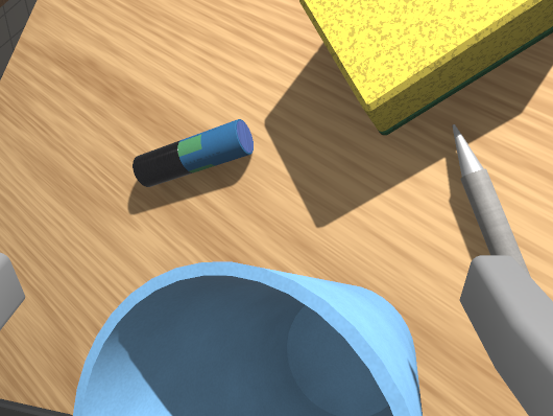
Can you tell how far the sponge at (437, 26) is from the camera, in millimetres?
148
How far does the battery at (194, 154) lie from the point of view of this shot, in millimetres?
211
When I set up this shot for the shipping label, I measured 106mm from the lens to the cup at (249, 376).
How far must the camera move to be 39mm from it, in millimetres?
67
